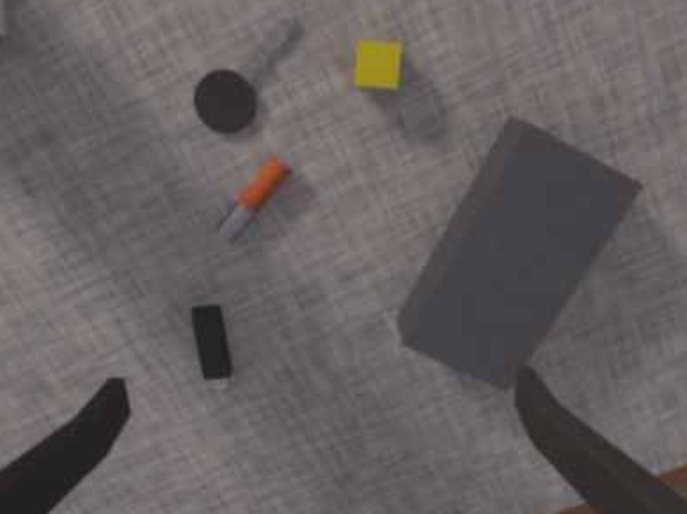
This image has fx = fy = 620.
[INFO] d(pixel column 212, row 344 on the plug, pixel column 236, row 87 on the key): 5 in.
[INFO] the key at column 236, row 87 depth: 11 in.
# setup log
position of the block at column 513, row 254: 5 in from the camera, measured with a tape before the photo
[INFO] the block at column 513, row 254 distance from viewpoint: 5 in.
